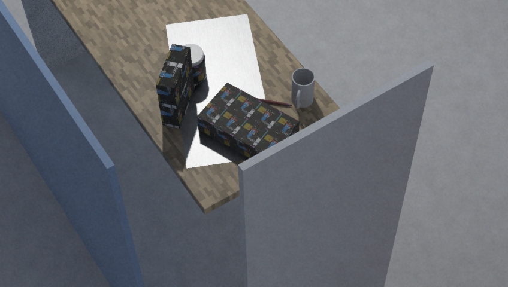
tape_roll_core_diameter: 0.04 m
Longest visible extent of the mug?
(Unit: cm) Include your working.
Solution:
Distance from the camera ~ 285.6 cm
Endpoints: (302, 107), (303, 68)
Size in the image = sqrt((303 - 302)**2 + (107 - 68)**2) = 39 px
Focal length ~ 960 px
Actual size = distance from the camera * size in the image / focal length = 285.6 * 39 / 960 = 11.6 cm
